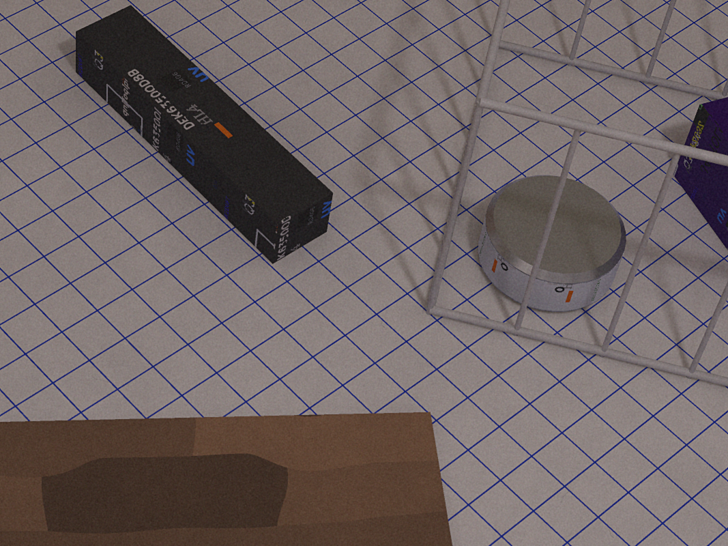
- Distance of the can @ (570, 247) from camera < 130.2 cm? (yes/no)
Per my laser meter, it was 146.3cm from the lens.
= No.
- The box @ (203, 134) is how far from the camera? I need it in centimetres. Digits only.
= 148.9
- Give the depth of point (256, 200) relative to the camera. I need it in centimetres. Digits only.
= 145
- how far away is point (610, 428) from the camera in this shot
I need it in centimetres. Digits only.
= 141.3
